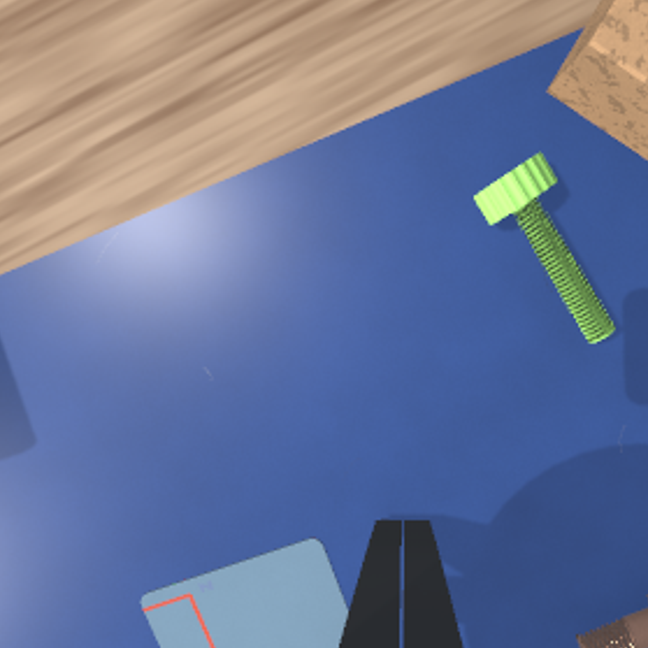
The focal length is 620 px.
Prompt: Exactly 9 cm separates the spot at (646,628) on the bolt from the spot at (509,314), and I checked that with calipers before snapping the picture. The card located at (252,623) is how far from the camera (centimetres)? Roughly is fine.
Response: 17

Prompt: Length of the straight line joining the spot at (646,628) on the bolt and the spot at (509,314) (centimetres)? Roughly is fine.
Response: 9

